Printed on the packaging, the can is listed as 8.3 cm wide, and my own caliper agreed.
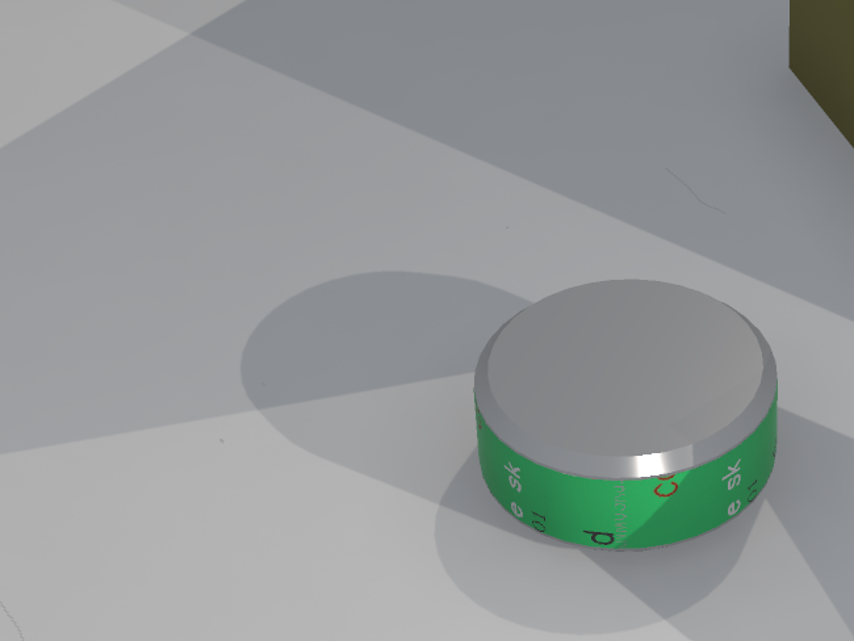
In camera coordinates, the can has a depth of 72.3 cm.
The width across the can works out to 8.3 cm.
